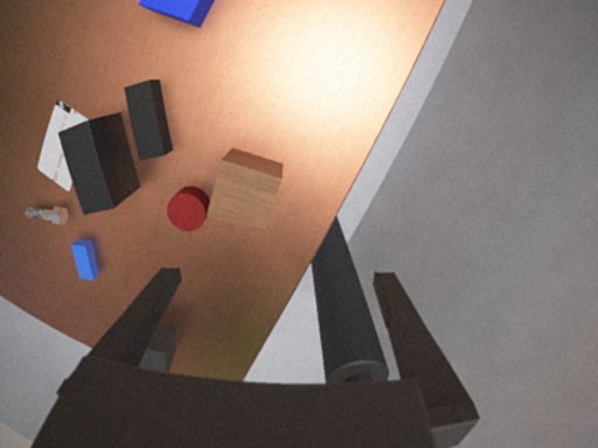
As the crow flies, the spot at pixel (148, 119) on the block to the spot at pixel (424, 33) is 25.1 centimetres.
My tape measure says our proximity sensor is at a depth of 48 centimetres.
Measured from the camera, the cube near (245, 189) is 23.1 centimetres away.
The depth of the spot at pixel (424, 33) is 22.1 centimetres.
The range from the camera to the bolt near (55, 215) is 26.2 centimetres.
